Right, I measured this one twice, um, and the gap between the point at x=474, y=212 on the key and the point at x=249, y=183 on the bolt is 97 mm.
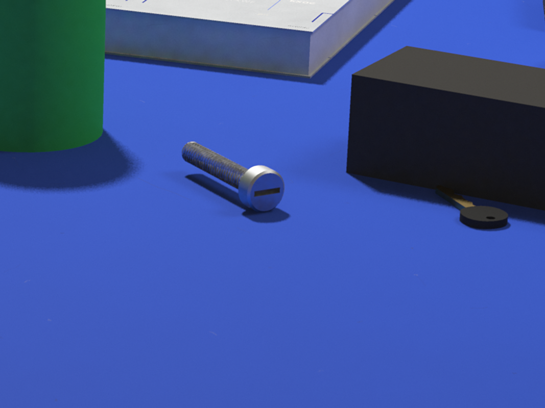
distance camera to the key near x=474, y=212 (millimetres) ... 1034
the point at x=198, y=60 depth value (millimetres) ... 1256
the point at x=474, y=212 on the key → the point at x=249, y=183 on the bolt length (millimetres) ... 97
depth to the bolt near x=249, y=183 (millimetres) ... 1023
